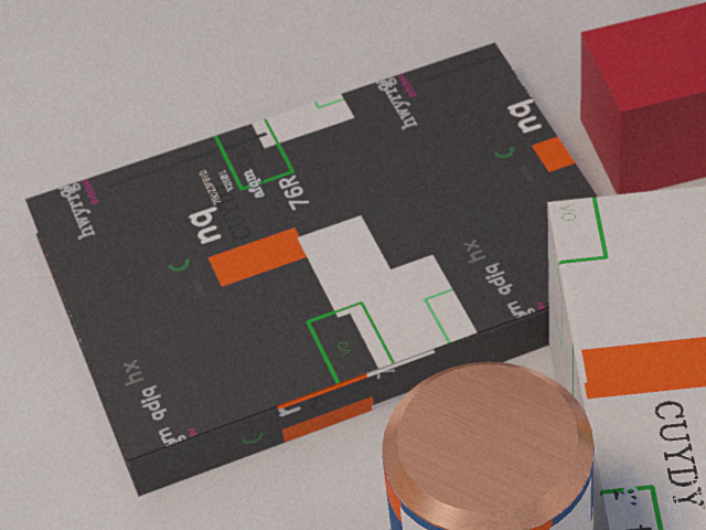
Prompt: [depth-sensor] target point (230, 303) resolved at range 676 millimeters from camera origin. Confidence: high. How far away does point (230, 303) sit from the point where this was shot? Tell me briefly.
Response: It's 676 millimeters, as stated.

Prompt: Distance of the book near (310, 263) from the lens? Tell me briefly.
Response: 685 millimeters from the camera.

